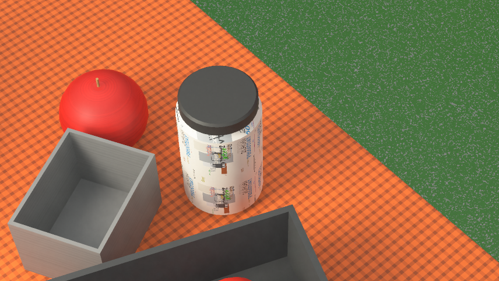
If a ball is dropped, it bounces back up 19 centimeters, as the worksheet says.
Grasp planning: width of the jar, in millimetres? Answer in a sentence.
The jar measures 72 mm across.
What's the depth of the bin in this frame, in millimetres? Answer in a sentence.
The range from the camera to the bin is 946 mm.
